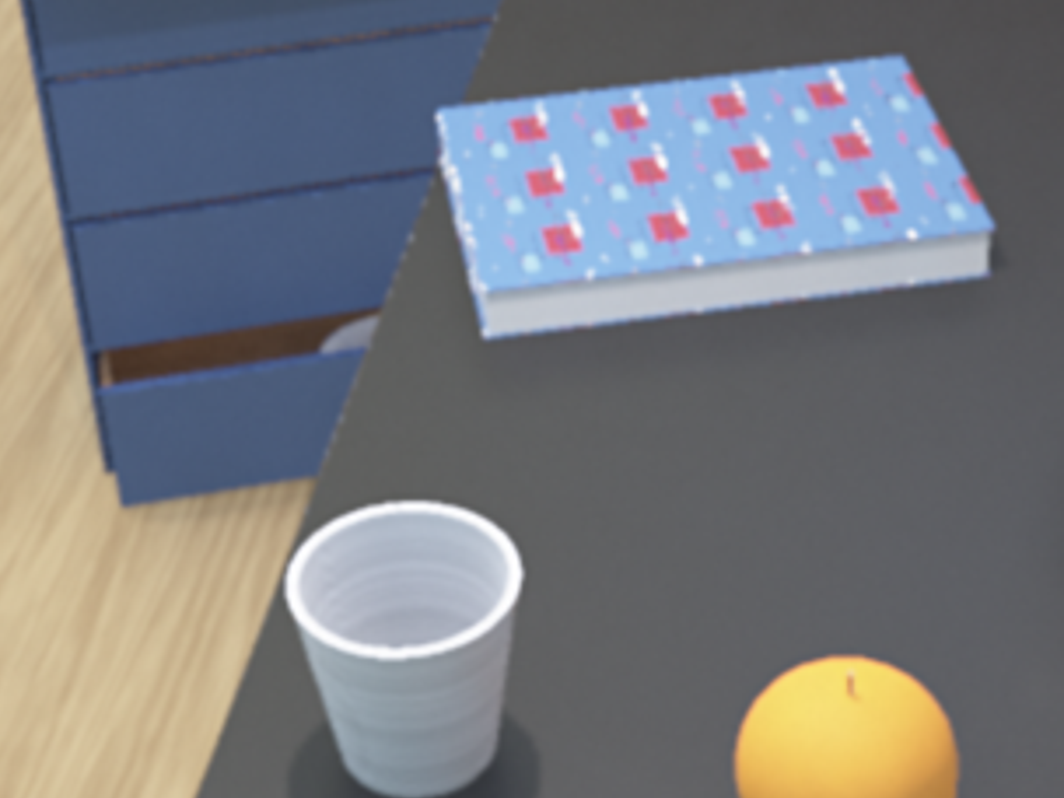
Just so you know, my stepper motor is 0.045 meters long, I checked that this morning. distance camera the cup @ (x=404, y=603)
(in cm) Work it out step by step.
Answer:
Physical size ≈ 11.1 cm
Opposite edges: (402, 505), (402, 796)
Apparent size = 796 − 505 = 291 px
Focal length ≈ 2640 px
Depth = focal length × physical size / apparent size = 2640 × 11.1 / 291 = 100.7 cm
